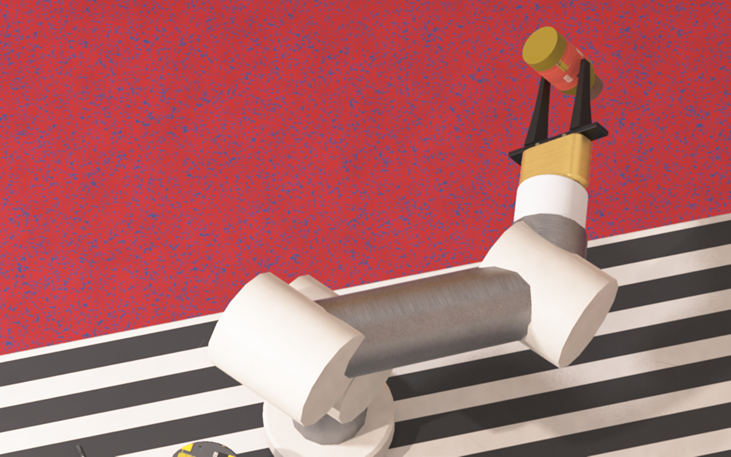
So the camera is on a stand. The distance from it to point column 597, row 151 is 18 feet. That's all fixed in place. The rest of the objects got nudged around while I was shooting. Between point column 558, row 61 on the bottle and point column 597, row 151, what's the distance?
Approximately 5.1 feet
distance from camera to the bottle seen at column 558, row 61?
Approximately 12.9 feet
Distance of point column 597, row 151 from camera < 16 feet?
No
